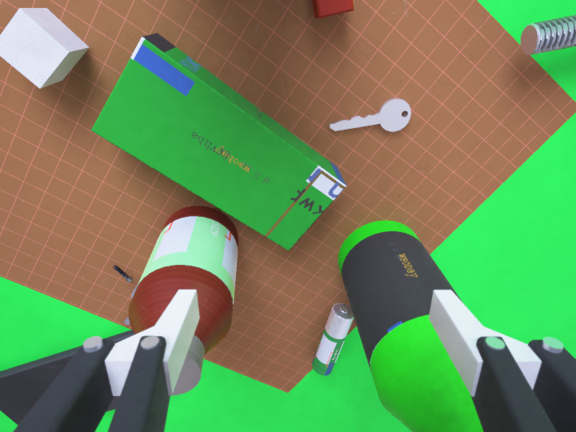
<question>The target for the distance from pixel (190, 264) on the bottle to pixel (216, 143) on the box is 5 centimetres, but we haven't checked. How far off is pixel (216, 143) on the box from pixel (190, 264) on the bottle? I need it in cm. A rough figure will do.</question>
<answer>My estimate is 7 centimetres.</answer>
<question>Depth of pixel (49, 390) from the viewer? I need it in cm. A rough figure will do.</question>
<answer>I'd say 9 centimetres.</answer>
